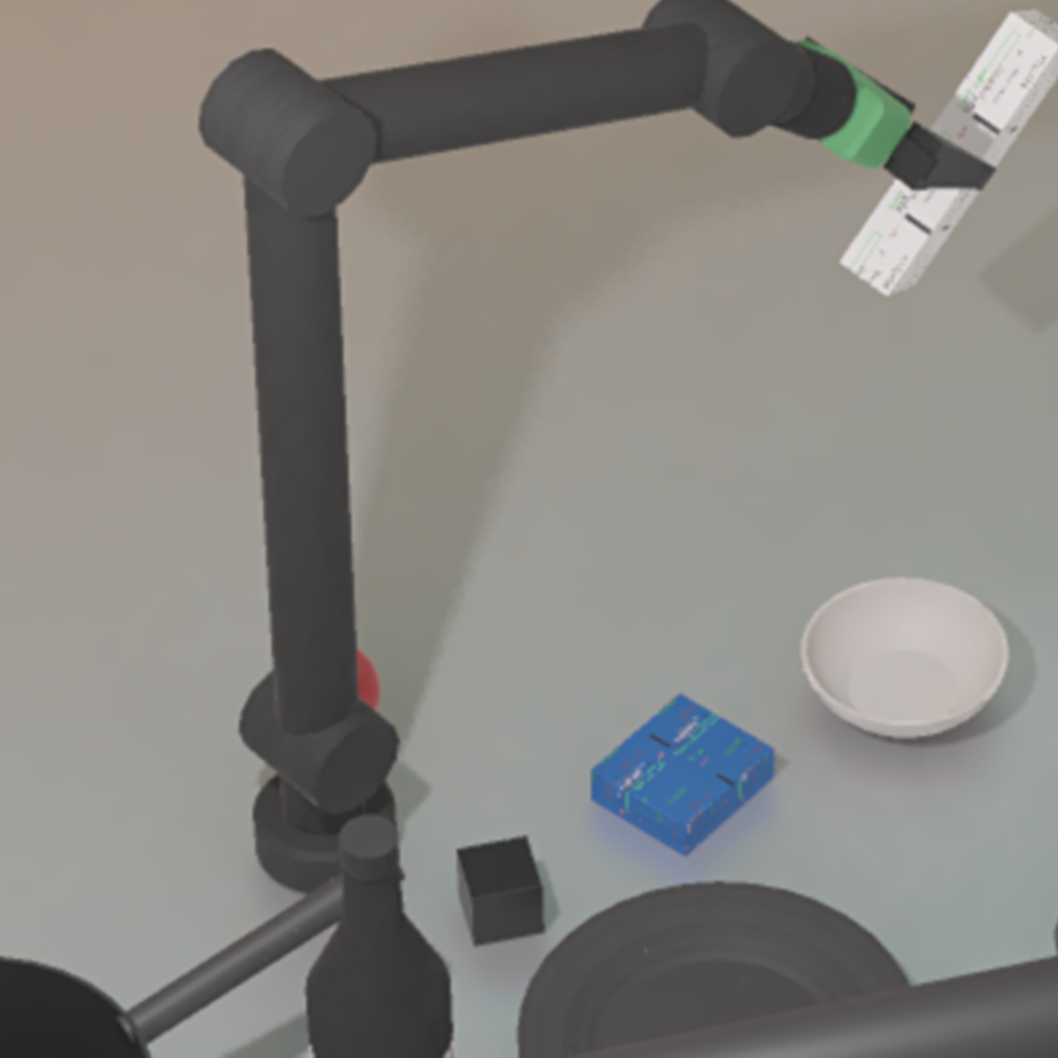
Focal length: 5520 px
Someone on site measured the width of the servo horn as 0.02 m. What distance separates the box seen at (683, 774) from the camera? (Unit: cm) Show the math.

Real size ≈ 8.6 cm
Endpoints: (629, 820), (735, 726)
Size in the image = sqrt((735 - 629)^2 + (820 - 726)^2) = 142 px
Distance from the camera = focal length * real size / size in the image = 5520 * 8.6 / 142 = 334.3 cm
